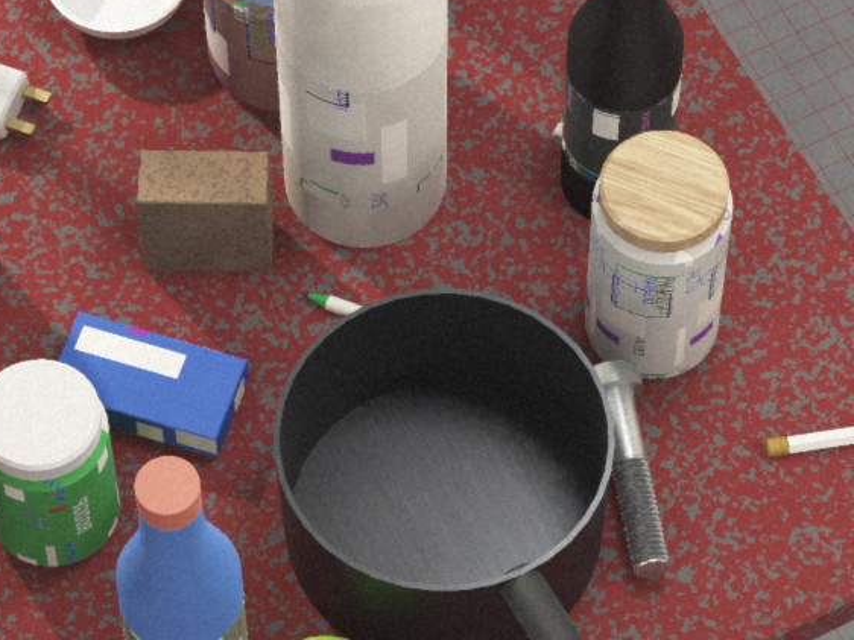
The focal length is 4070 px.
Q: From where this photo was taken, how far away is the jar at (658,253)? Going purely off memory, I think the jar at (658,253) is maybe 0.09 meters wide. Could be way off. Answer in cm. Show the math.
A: True size ≈ 6.8 cm
Endpoints: (590, 250), (725, 259)
Size in pixels = sqrt((725 - 590)^2 + (259 - 250)^2) = 135 px
Distance from the camera = focal length * true size / size in pixels = 4070 * 6.8 / 135 = 205.0 cm
